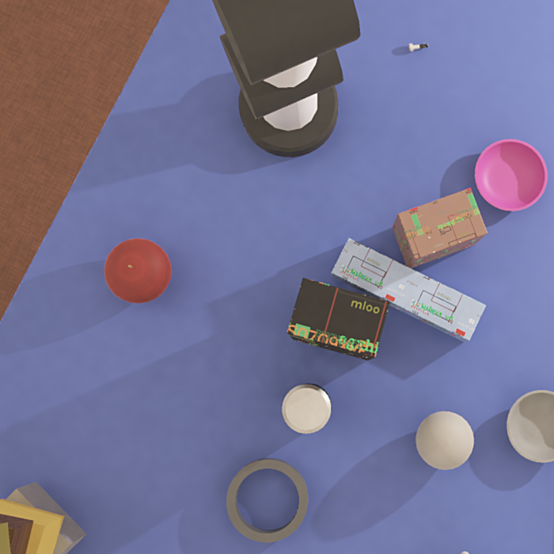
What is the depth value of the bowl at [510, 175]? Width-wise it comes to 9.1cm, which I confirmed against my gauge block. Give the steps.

Real size = 9.1 cm (as stated)
Edges: (475, 174), (547, 174)
Apparent size = 547 - 475 = 72 px
Focal length ≈ 870 px
Depth = focal length * real size / apparent size = 870 * 9.1 / 72 = 110.0 cm
